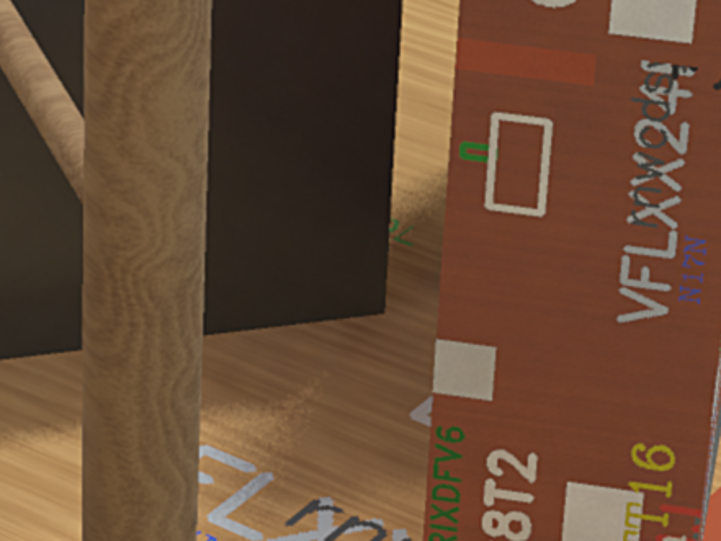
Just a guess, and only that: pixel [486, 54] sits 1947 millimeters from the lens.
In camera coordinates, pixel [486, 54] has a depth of 607 millimeters.
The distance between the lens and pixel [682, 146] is 609 millimeters.
